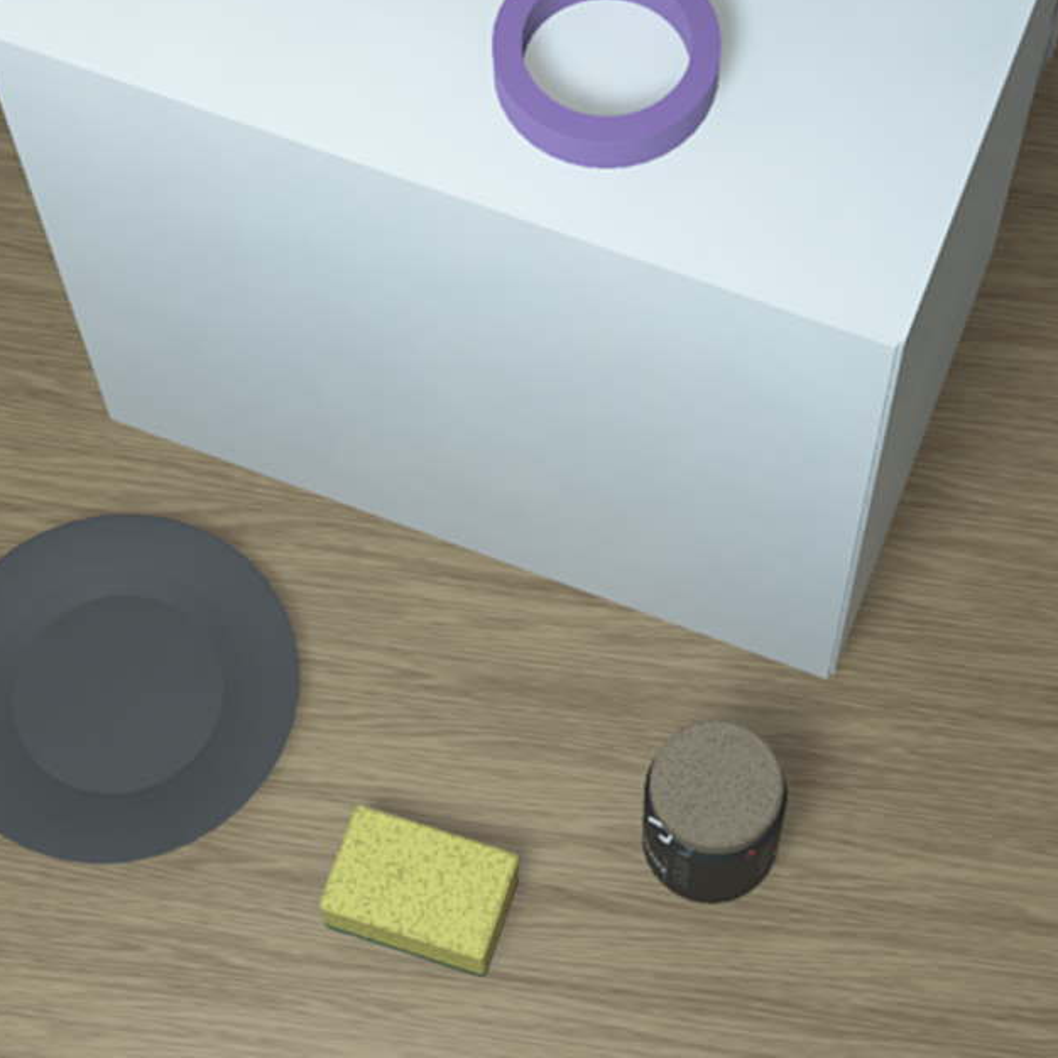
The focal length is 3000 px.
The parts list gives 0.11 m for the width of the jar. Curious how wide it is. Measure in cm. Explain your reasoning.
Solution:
Real size = 11.0 cm (from the question)
No estimate is needed, so the answer is 11.0 cm.
